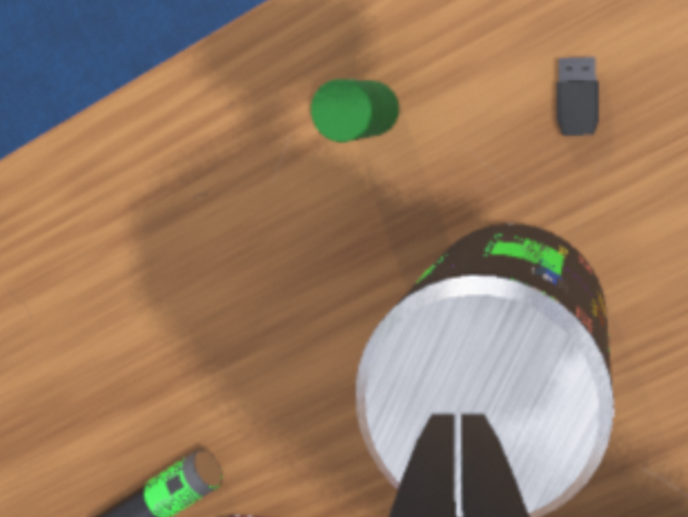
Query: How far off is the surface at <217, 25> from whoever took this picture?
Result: 124 cm.
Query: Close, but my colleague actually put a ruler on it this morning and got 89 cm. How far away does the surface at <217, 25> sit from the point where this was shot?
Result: 89 cm.
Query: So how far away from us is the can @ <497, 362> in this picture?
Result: 17 cm.
